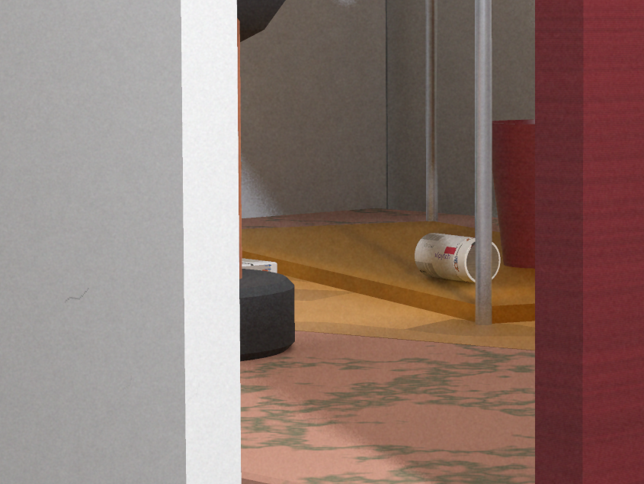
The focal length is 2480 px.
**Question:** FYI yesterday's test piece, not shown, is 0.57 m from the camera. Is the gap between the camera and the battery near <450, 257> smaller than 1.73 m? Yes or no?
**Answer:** yes

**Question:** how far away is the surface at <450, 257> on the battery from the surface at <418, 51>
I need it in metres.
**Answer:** 0.7 m

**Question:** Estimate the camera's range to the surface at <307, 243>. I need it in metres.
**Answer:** 1.69 m

